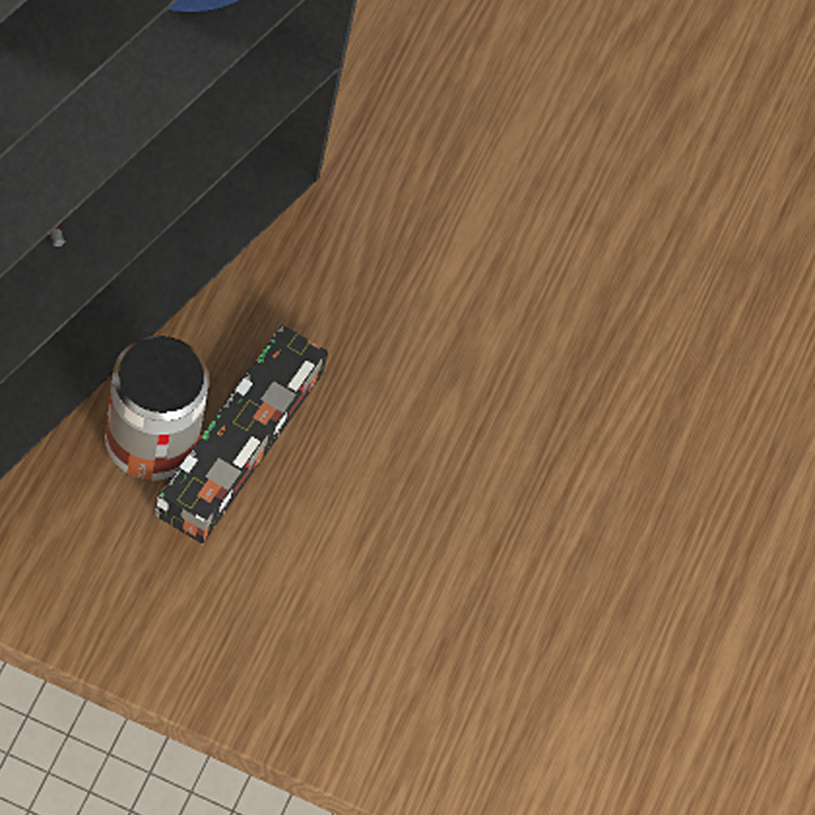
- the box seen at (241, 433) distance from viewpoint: 2.86m
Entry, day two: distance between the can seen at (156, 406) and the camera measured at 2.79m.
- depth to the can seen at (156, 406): 2.79m
